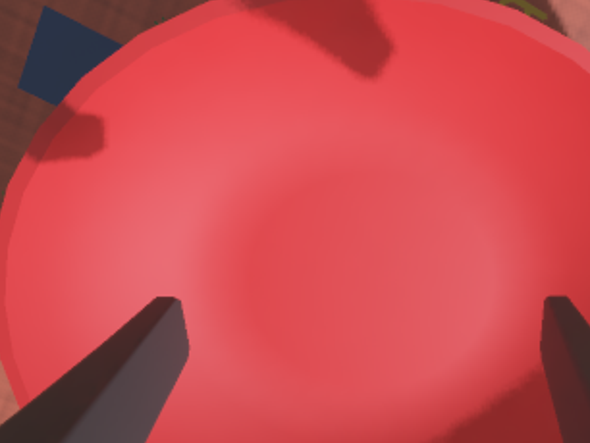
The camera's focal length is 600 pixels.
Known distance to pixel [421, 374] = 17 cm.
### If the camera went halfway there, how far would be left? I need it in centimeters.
8.5

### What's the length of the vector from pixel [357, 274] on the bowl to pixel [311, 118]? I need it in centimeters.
4.4

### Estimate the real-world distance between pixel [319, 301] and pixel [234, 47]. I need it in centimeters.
7.3

